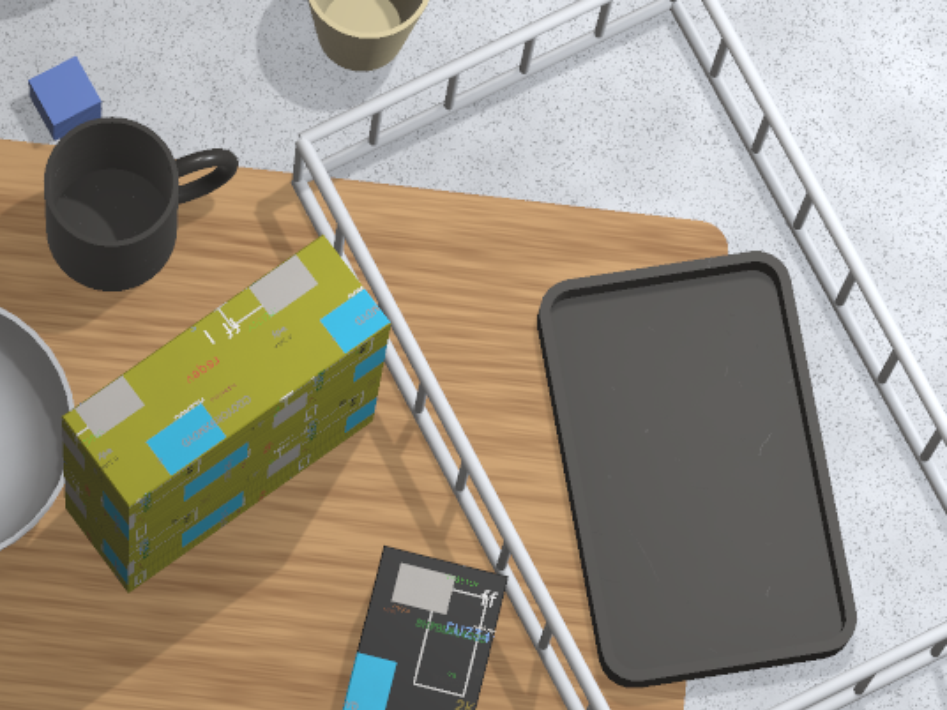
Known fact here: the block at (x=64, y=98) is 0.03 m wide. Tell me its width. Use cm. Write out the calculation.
Real size = 3.0 cm (from the question)
So the width is 3.0 cm.
